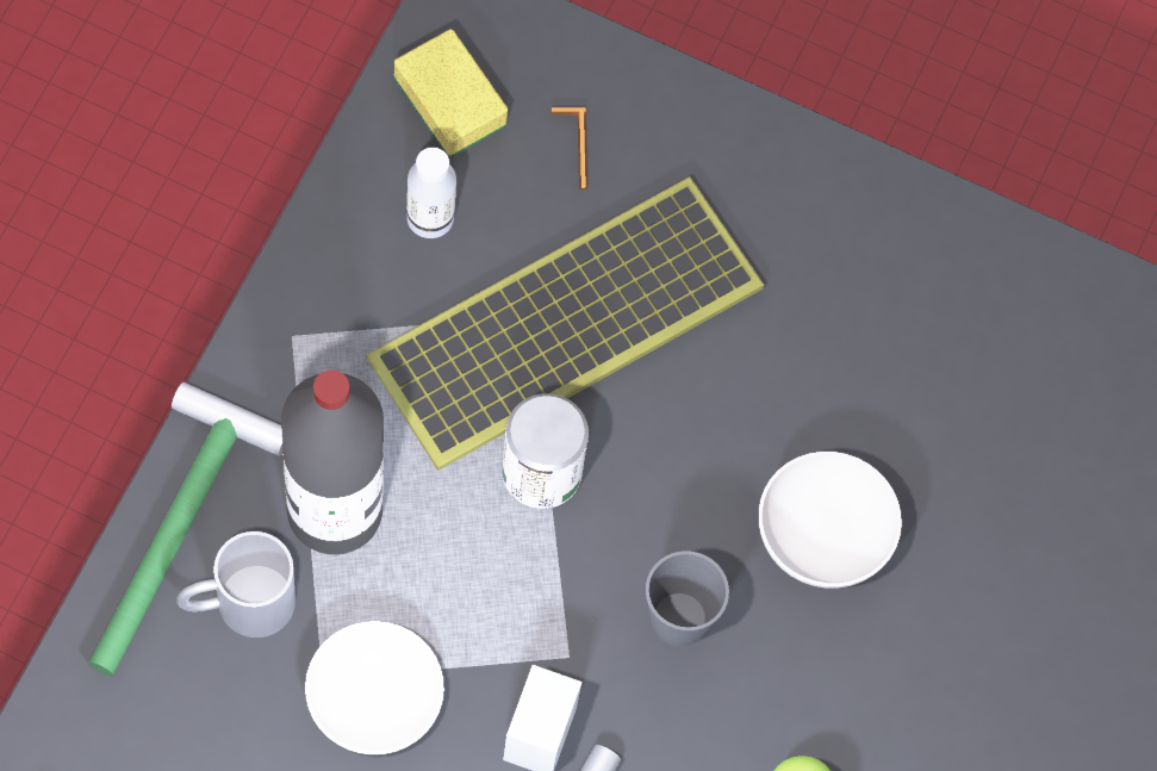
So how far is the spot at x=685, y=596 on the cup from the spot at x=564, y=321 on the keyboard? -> 0.29 meters
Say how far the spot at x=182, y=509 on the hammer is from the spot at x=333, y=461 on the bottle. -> 0.26 meters
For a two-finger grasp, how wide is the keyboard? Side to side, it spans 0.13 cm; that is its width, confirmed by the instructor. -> I think there's been a mix-up: it looks like 0.13 meters, not 0.13 cm.
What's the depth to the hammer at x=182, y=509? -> 3.17 meters
